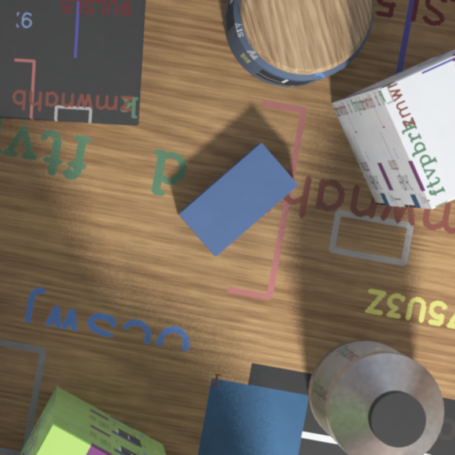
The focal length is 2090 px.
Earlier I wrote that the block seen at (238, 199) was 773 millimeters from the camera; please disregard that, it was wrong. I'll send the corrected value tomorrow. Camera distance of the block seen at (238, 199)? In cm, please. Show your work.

Actual span ≈ 3.5 cm
Edges: (218, 177), (256, 221)
Span in the image = √((256 - 218)² + (221 - 177)²) = 58 px
Depth = focal length × actual span / span in the image = 2090 × 3.5 / 58 = 126.1 cm
